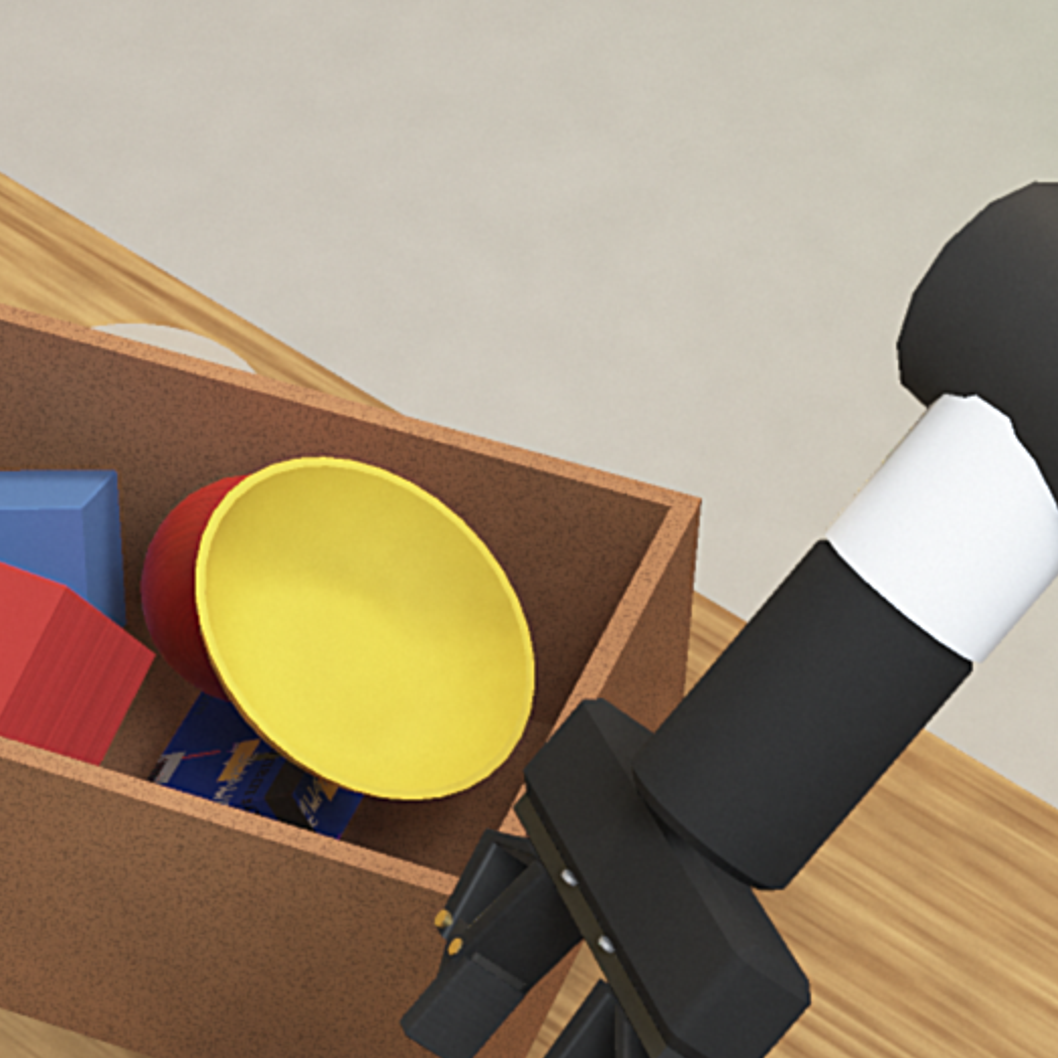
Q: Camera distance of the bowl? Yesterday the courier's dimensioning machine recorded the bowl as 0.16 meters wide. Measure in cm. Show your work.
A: Real size = 16.0 cm (from the question)
Opposite edges: (237, 488), (488, 771)
Size in the image = √((488 − 237)² + (771 − 488)²) = 378 px
Focal length ≈ 4520 px
Distance = focal length × real size / size in the image = 4520 × 16.0 / 378 = 191.3 cm
